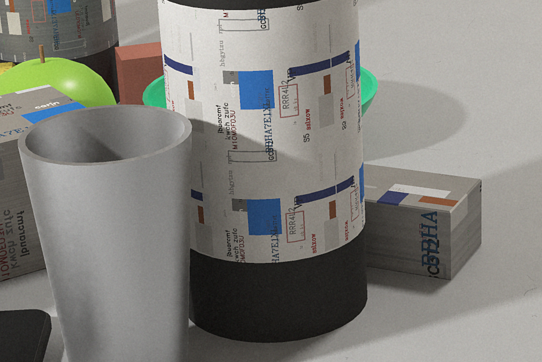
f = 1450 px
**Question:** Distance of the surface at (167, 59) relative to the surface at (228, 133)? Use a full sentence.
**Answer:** The direct distance between the surface at (228, 133) and the surface at (167, 59) works out to 44 millimeters.

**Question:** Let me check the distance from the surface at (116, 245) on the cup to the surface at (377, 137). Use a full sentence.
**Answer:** From the surface at (116, 245) on the cup to the surface at (377, 137) it is 346 millimeters.

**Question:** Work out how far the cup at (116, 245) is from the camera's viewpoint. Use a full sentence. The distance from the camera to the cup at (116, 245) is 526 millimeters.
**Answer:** The z-distance from the camera to the cup at (116, 245) is 526 millimeters.

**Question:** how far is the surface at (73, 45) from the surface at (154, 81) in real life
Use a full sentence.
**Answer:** From the surface at (154, 81) to the surface at (73, 45) it is 70 millimeters.

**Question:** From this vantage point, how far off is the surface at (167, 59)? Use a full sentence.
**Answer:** The range from the camera to the surface at (167, 59) is 582 millimeters.

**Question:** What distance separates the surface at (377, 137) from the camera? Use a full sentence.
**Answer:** The range from the camera to the surface at (377, 137) is 818 millimeters.

